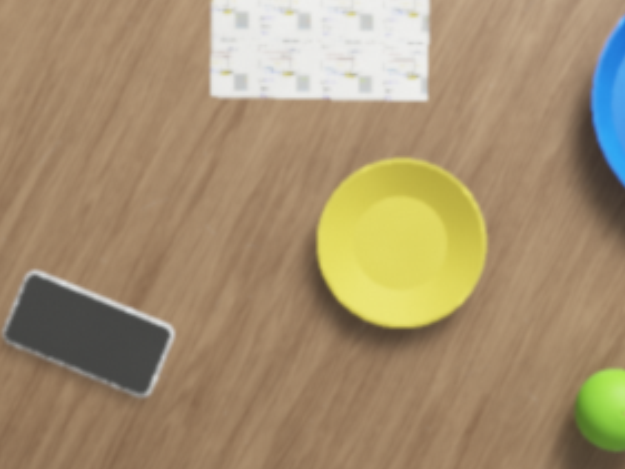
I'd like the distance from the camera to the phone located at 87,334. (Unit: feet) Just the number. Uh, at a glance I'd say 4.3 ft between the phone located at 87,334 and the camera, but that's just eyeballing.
5.3

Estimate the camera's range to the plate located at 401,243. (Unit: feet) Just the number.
5.4

